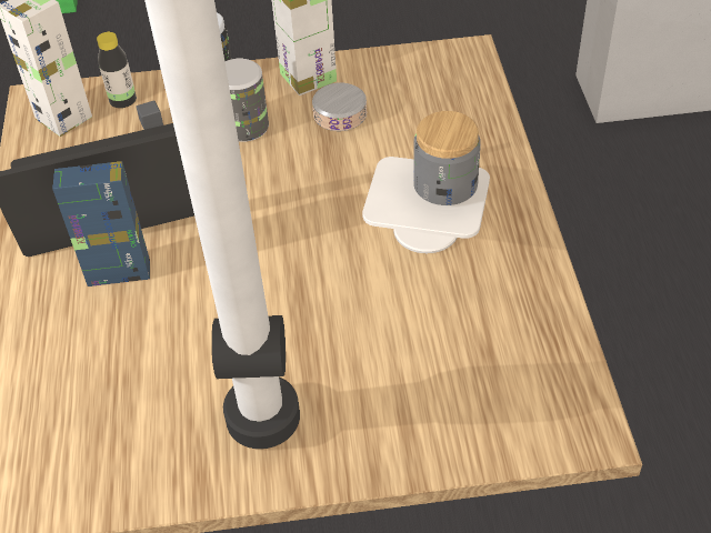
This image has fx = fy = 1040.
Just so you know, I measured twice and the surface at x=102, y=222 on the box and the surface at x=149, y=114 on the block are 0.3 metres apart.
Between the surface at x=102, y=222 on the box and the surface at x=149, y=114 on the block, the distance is 0.3 metres.
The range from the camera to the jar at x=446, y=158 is 1.2 metres.
